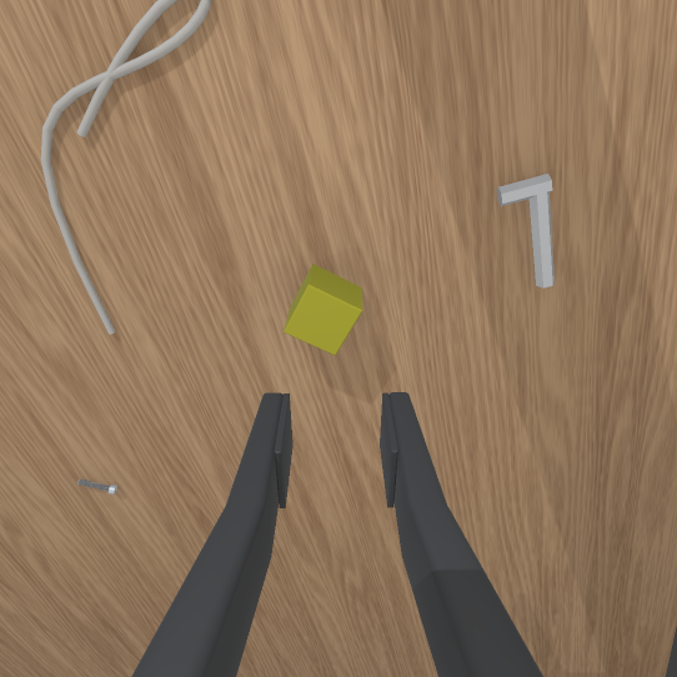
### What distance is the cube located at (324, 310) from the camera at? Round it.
0.22 m

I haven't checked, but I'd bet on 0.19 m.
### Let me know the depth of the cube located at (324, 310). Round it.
0.22 m

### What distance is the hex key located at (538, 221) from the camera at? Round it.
0.21 m

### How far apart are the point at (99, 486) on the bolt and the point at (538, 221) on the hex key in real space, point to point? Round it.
0.31 m

